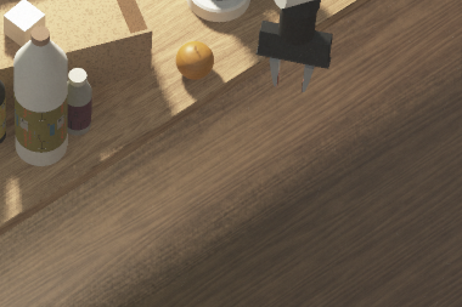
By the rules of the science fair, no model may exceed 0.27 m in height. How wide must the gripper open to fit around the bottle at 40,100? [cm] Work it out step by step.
Distance ≈ 425.6 cm
Endpoints: (15, 95), (67, 95)
Size in the image = 67 - 15 = 52 px
Focal length ≈ 2600 px
Actual size = distance × size in the image / focal length = 425.6 × 52 / 2600 = 8.5 cm
